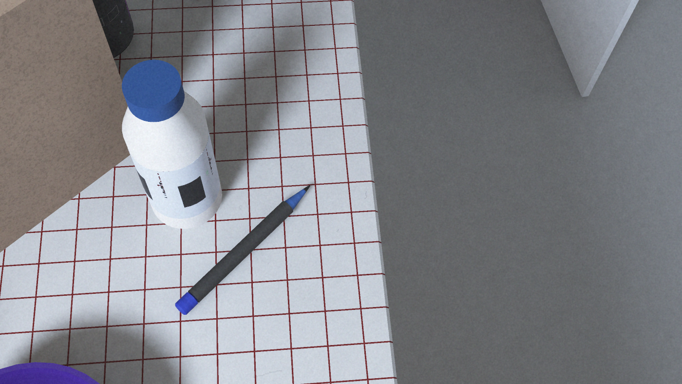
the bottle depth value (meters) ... 0.439
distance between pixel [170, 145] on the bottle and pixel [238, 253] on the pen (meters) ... 0.096
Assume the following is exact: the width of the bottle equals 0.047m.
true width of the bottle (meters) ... 0.047
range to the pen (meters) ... 0.535
